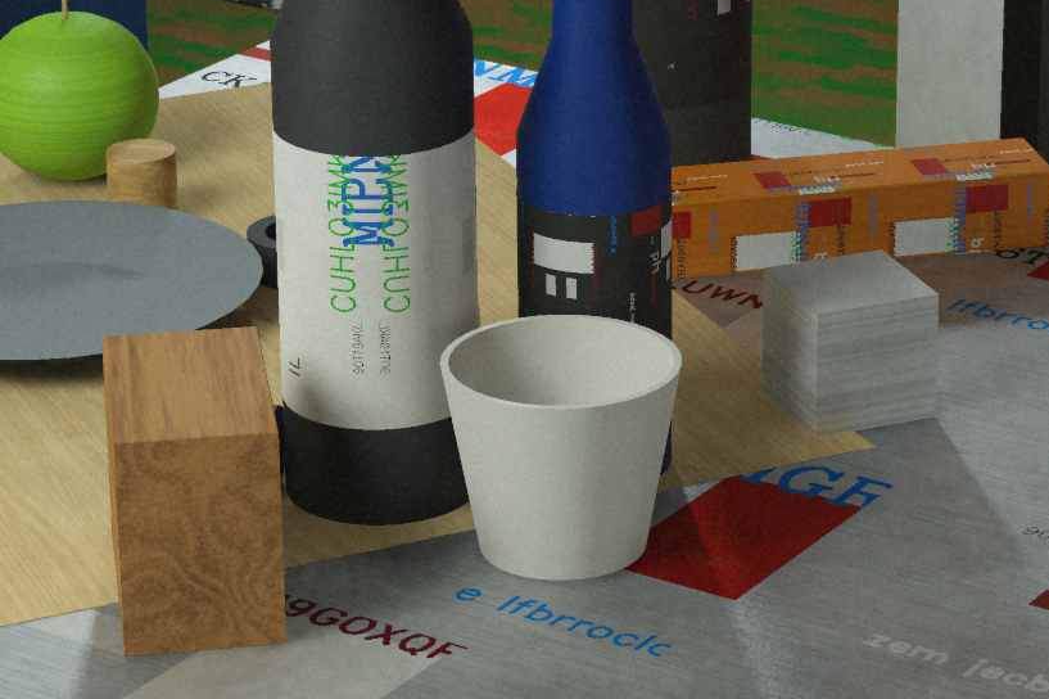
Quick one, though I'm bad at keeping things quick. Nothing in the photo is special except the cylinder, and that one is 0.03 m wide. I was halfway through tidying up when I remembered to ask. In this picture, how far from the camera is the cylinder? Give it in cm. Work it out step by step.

Real size ≈ 3.0 cm (your figure)
Edge pixels: (106, 176), (176, 173)
Apparent size = √((176 − 106)² + (176 − 173)²) = 70 px
Focal length ≈ 4040 px
Distance from the camera = focal length × real size ÷ apparent size = 4040 × 3.0 ÷ 70 = 173.1 cm
